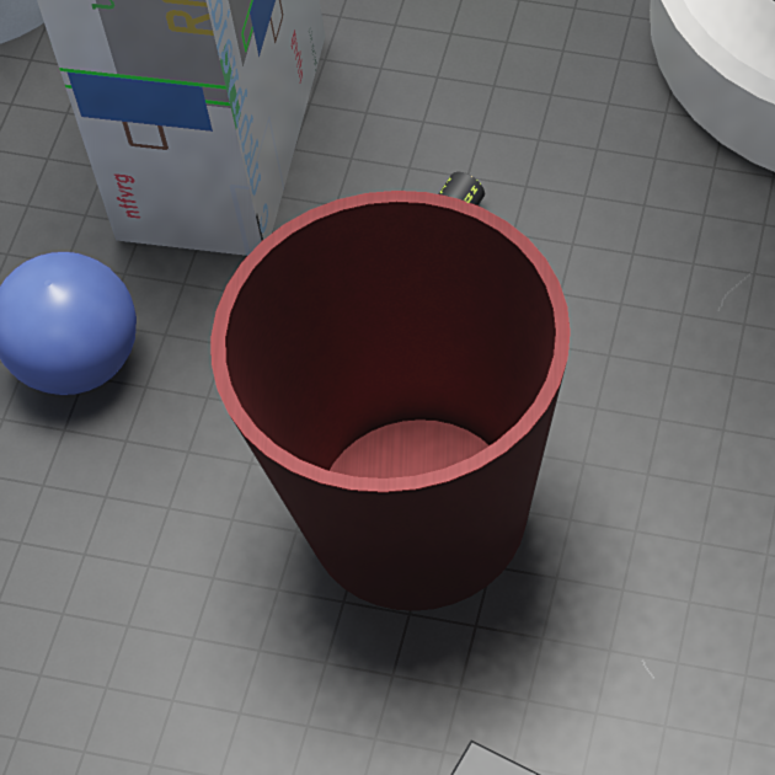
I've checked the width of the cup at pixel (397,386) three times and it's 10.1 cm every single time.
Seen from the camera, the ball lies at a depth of 71.1 cm.
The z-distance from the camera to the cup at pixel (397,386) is 72.1 cm.
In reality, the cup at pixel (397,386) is 10.1 cm wide.
